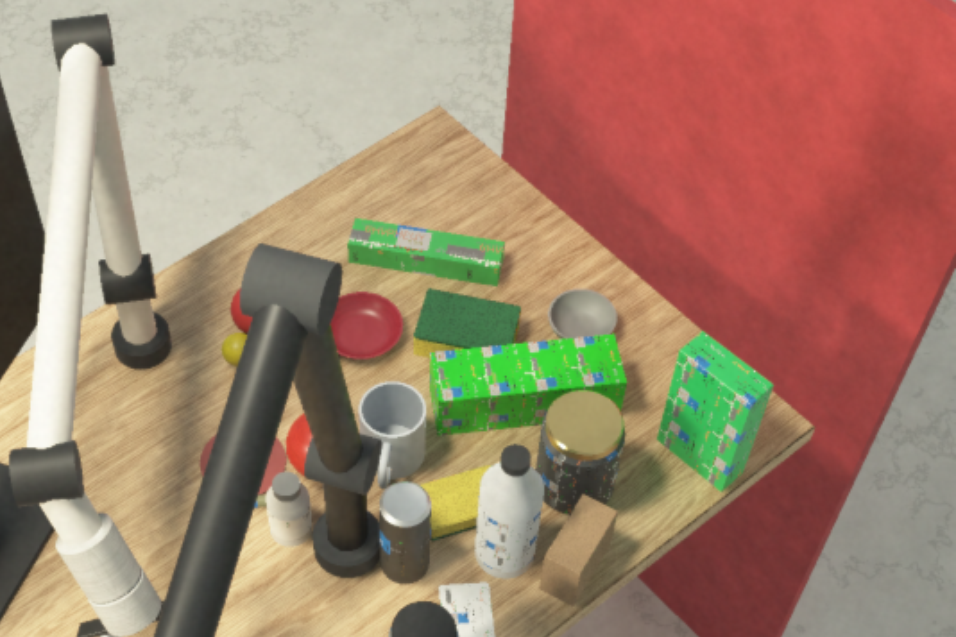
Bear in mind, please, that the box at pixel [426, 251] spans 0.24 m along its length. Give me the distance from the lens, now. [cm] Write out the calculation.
Real size = 24.0 cm (from the question)
Edges: (350, 240), (502, 264)
Size in the image = √((502 - 350)² + (264 - 240)²) = 154 px
Focal length ≈ 1530 px
Depth = focal length · real size / size in the image = 1530 · 24.0 / 154 = 238.4 cm
